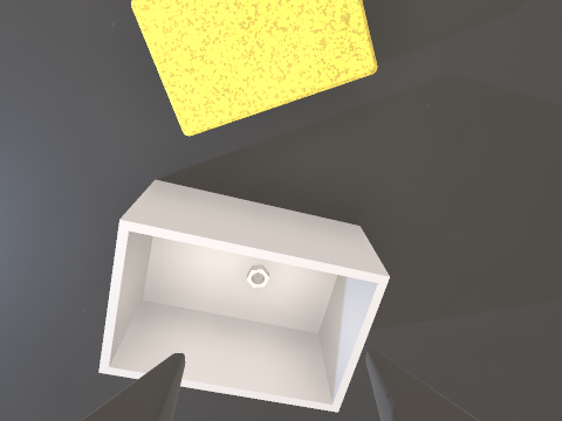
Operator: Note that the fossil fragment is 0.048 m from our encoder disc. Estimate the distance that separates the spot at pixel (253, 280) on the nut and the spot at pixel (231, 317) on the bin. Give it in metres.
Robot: 0.034 m
